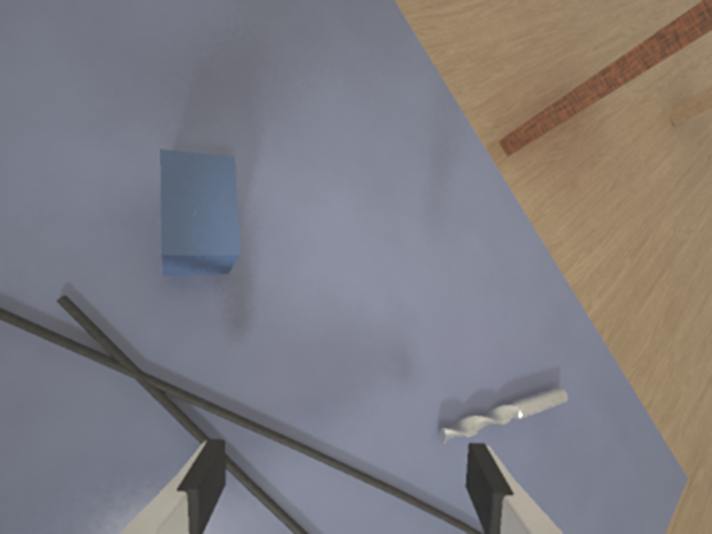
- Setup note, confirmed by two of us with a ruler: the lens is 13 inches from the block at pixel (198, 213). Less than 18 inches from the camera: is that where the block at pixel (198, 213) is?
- Yes.
